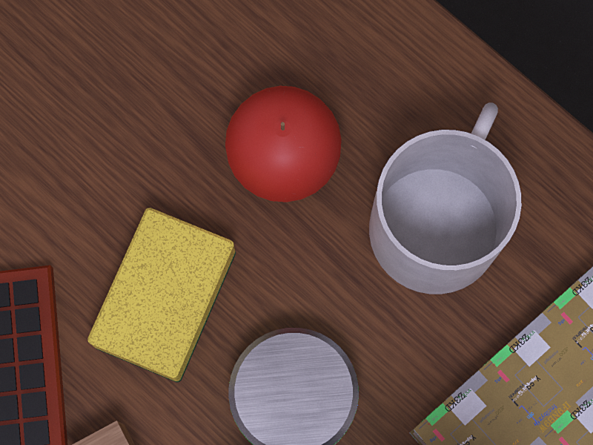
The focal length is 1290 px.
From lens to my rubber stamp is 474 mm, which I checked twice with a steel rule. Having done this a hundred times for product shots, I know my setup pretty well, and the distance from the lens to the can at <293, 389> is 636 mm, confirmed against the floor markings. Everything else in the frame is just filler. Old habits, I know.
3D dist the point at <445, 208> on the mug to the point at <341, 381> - 112 mm
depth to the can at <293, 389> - 636 mm
